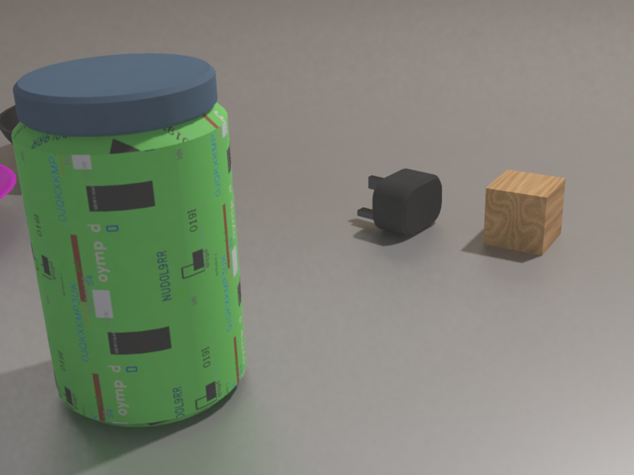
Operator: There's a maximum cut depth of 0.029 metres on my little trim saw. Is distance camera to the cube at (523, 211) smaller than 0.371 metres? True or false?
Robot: false
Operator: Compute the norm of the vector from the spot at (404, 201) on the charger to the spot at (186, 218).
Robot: 0.218 metres
